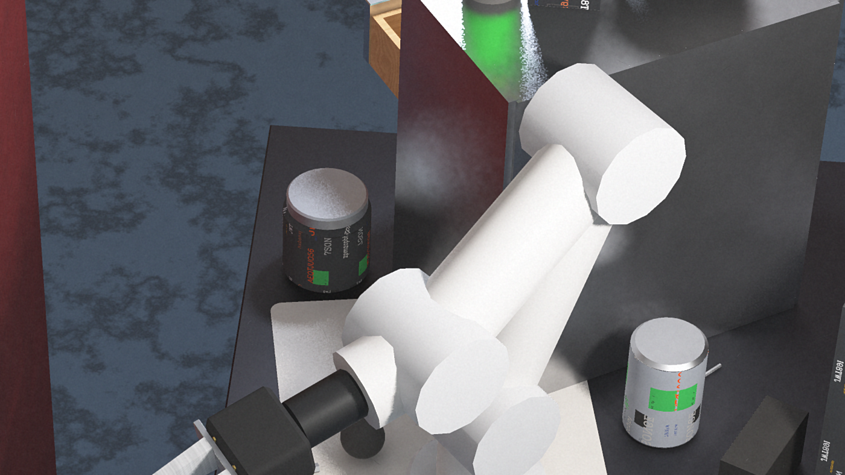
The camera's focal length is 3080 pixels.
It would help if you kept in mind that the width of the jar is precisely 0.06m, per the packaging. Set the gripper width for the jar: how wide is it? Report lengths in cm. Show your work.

True span = 6.0 cm (from the question)
So the width is 6.0 cm.
